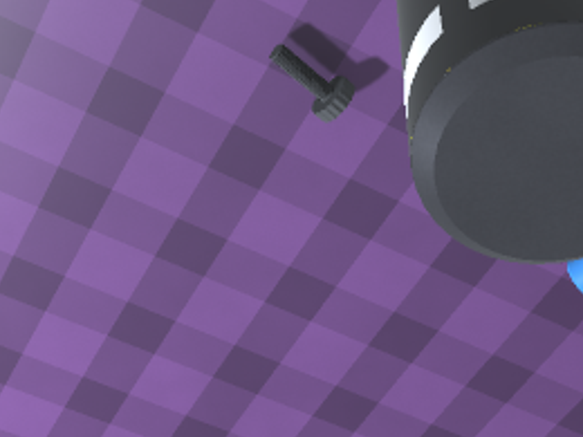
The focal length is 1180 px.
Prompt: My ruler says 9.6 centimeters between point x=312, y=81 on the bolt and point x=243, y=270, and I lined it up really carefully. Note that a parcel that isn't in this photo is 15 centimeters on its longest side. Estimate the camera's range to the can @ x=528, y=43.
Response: 23.2 centimeters

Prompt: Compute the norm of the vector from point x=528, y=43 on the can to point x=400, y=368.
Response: 27.9 centimeters

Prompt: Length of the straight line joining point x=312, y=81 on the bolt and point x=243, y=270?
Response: 9.6 centimeters

